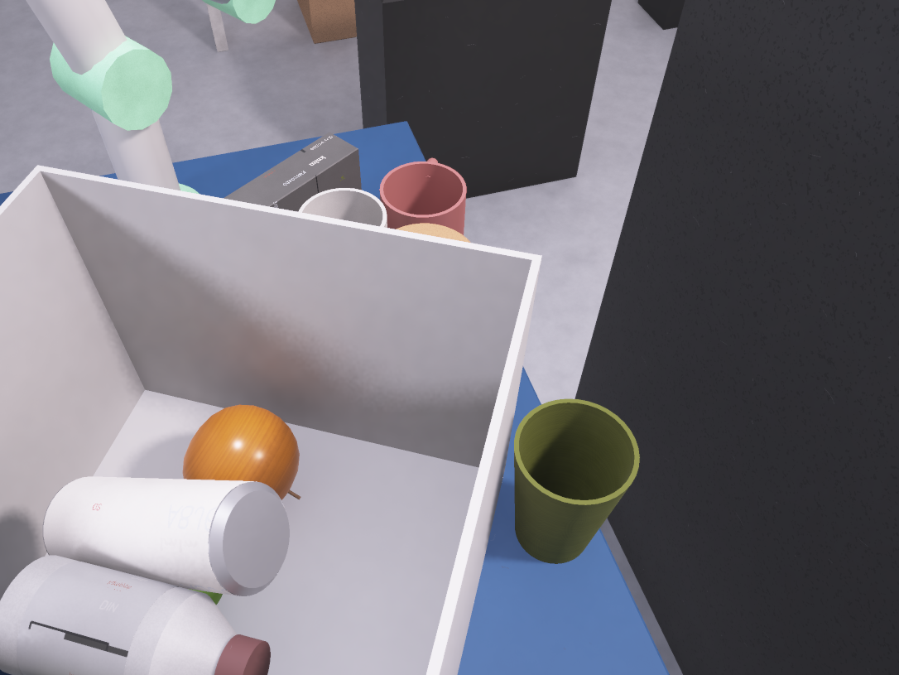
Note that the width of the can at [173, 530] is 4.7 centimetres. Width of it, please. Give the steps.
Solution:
Real span = 4.7 cm, as given
No estimate is needed, so the answer is 4.7 cm.
